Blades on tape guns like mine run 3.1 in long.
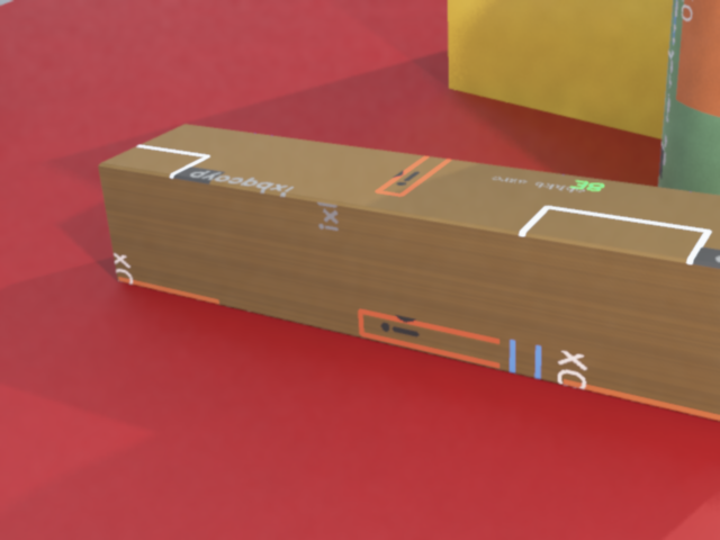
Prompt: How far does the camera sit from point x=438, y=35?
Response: 23.5 in

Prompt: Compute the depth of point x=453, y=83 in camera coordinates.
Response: 19.3 in

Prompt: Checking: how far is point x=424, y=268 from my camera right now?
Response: 10.1 in

